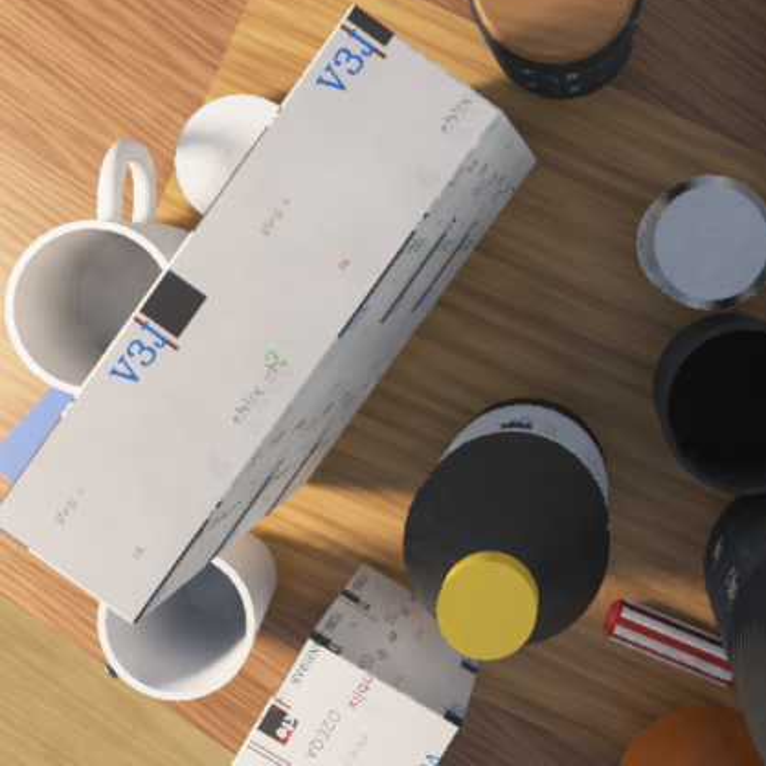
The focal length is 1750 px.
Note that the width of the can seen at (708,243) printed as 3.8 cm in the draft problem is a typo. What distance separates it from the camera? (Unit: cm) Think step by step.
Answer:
Real size ≈ 5.2 cm
Edge pixels: (663, 289), (756, 195)
Apparent size = √((756 − 663)² + (289 − 195)²) = 132 px
Depth = focal length × real size ÷ apparent size = 1750 × 5.2 ÷ 132 = 68.9 cm
